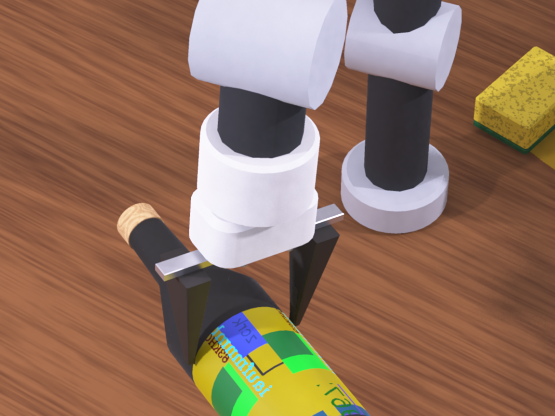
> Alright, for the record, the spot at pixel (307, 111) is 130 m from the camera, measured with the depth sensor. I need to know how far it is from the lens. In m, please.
Roughly 1.8 m. The 130 m figure must have the wrong number or unit.
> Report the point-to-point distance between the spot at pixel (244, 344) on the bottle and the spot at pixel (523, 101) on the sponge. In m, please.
About 0.53 m
